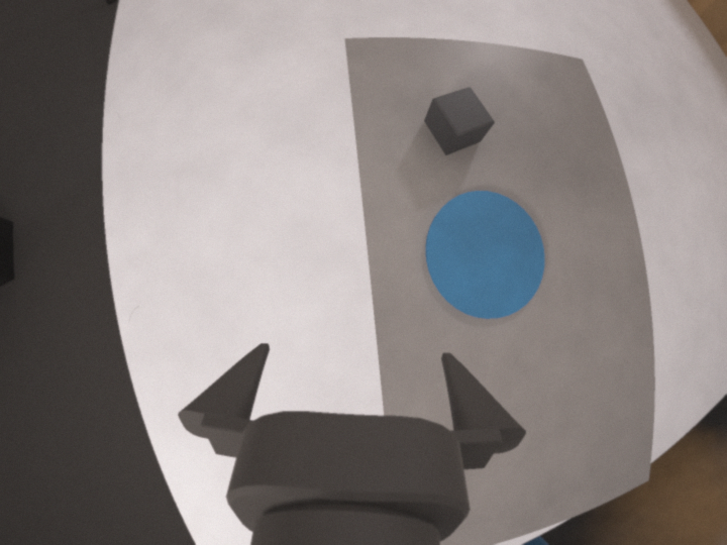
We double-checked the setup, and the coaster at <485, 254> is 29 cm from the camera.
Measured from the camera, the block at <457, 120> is 27 cm away.
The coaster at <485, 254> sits 29 cm from the camera.
